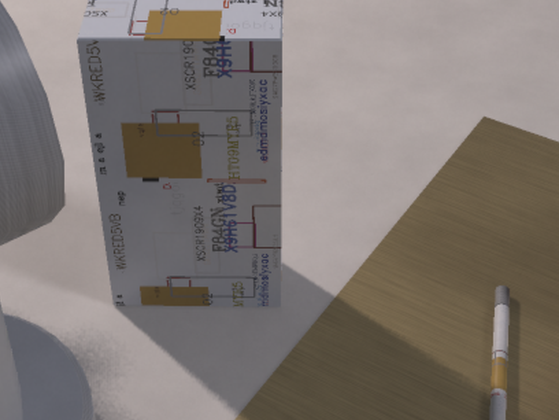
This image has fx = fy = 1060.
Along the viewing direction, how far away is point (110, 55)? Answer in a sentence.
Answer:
I'd say 454 millimeters.
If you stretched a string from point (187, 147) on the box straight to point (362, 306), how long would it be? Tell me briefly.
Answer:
Roughly 136 millimeters in a straight line.
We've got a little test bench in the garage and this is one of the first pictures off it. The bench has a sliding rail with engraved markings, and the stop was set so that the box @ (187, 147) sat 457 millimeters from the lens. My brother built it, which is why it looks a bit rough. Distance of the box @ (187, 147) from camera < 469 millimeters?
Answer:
Yes
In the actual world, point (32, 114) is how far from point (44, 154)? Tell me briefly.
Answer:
14 millimeters
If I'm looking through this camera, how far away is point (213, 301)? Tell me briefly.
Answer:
520 millimeters.
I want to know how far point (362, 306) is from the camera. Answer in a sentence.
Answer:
It's 522 millimeters away.
